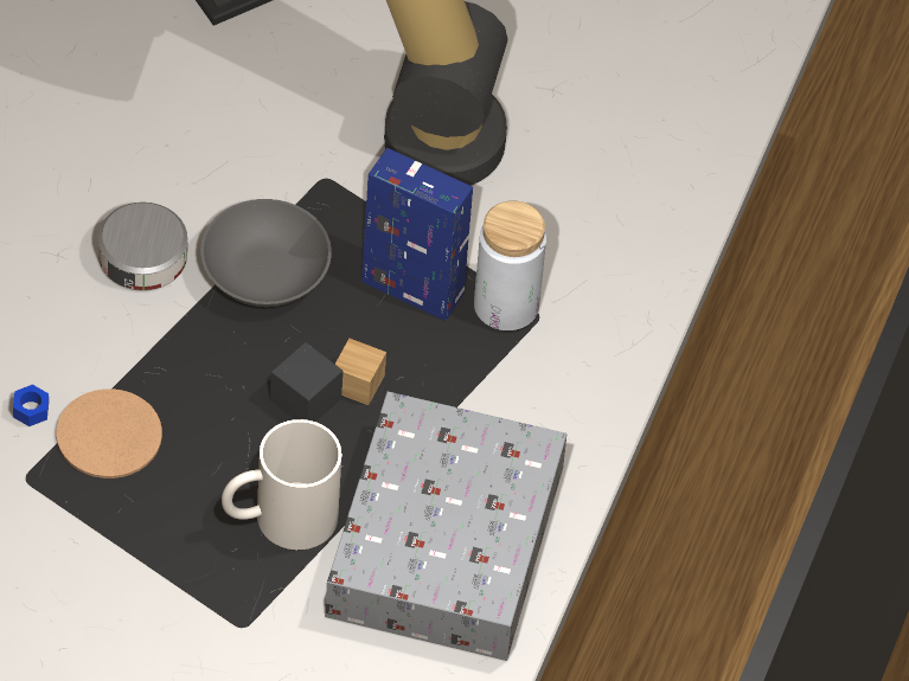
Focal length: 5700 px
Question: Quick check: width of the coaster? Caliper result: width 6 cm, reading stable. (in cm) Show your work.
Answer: Actual size = 6.0 cm (given)
No estimate is needed, so the answer is 6.0 cm.
